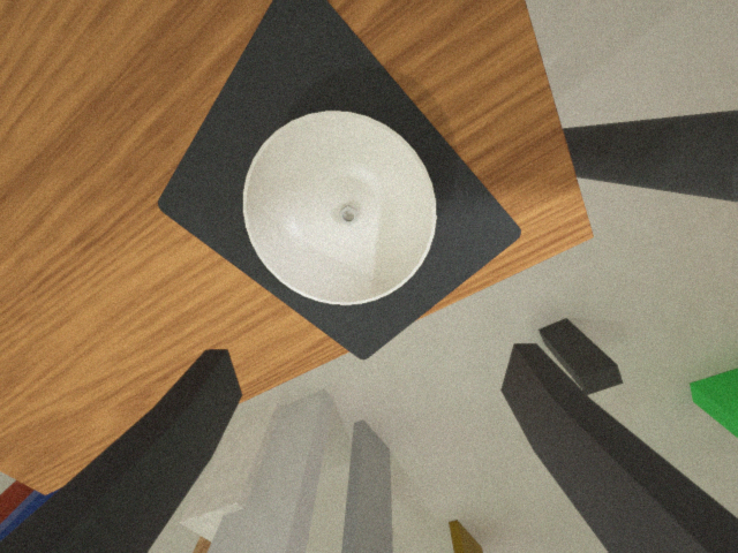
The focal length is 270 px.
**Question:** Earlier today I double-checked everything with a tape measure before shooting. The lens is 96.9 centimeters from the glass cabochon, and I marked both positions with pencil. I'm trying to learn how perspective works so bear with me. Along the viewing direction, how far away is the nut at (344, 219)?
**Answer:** 30.4 centimeters

